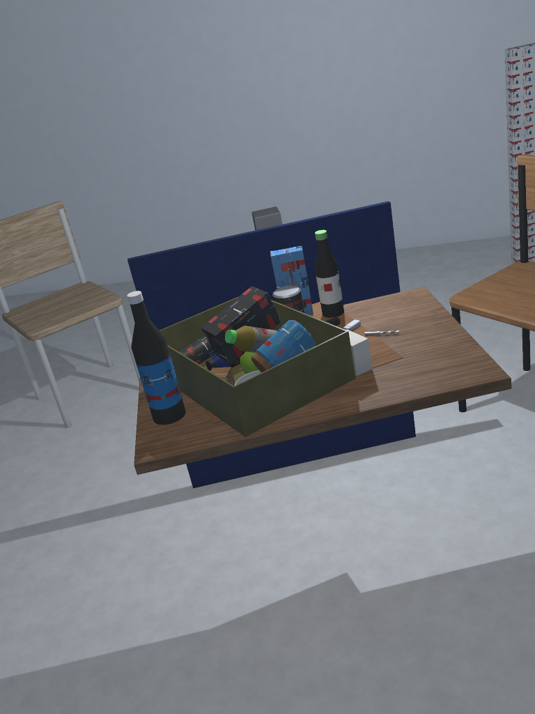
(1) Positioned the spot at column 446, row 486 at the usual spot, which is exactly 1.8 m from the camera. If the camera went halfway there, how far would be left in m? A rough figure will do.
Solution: 0.9 m
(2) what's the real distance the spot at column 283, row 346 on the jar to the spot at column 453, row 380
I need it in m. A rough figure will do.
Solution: 0.3 m
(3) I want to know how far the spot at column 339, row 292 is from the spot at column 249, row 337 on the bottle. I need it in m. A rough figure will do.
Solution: 0.3 m
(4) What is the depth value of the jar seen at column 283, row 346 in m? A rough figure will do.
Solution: 1.2 m
